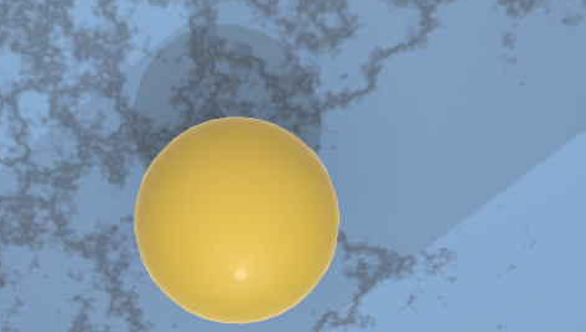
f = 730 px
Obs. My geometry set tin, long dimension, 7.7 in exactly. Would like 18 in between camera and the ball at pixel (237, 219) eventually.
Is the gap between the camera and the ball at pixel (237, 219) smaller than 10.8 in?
Yep.

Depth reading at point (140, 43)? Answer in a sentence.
Point (140, 43) sits 8.2 in from the camera.

